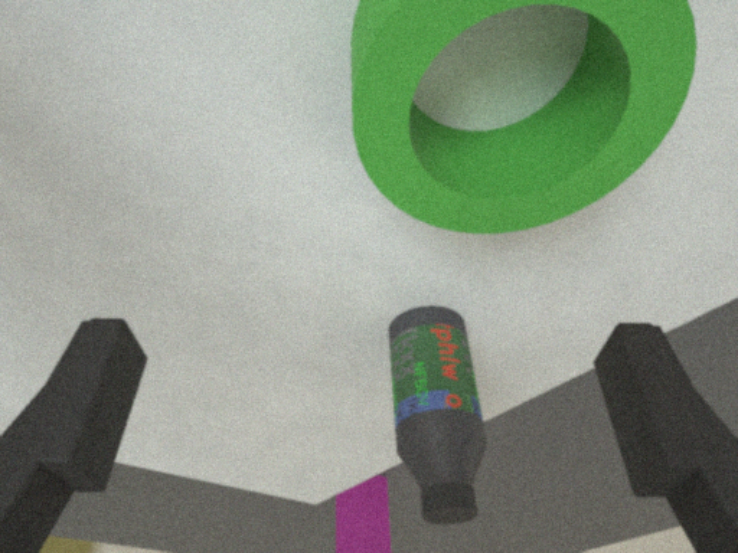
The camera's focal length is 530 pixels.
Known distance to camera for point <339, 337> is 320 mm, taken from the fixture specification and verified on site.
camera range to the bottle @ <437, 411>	257 mm
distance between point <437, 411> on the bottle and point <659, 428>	176 mm
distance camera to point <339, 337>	320 mm
